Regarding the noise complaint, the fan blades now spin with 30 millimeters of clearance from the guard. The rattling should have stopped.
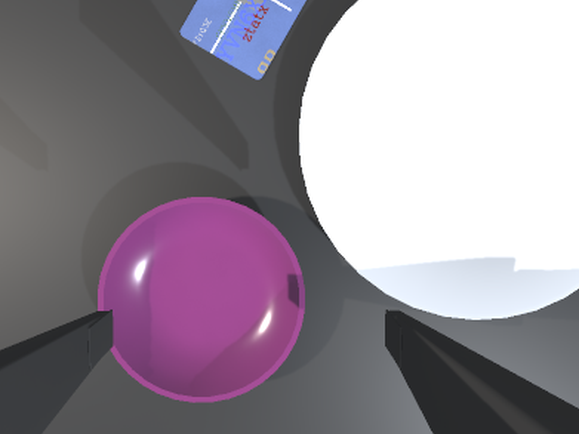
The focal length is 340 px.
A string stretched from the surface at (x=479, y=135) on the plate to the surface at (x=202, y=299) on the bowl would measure 186 millimeters.
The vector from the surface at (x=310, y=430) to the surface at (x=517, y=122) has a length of 219 millimeters.
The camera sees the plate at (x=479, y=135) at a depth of 195 millimeters.
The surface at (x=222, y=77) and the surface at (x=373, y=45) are 87 millimeters apart.
